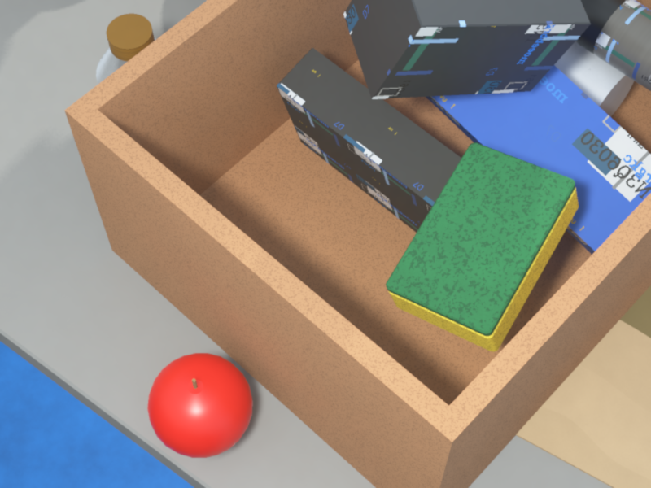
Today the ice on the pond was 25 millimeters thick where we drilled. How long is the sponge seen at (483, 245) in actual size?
It comes to about 114 millimeters.
